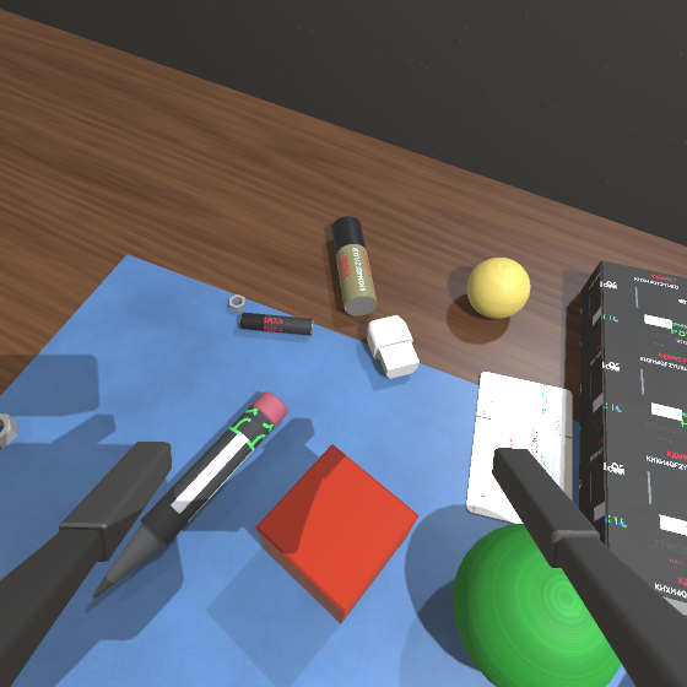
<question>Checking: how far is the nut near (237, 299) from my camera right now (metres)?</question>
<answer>0.334 m</answer>
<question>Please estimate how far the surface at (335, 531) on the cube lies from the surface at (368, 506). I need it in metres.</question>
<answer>0.017 m</answer>
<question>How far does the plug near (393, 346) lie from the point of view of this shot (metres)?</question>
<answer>0.304 m</answer>
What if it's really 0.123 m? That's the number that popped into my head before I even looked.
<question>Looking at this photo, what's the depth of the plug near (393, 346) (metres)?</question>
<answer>0.304 m</answer>
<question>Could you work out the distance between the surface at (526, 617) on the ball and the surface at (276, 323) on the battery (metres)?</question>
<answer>0.201 m</answer>
